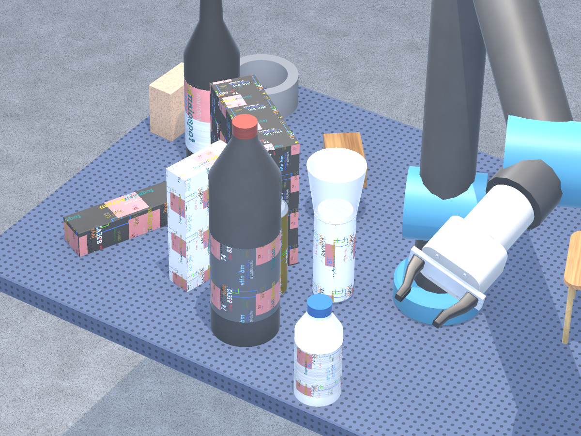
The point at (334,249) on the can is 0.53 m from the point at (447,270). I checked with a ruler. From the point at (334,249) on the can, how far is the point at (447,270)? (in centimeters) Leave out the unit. 53
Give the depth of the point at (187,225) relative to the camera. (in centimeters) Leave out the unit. 259
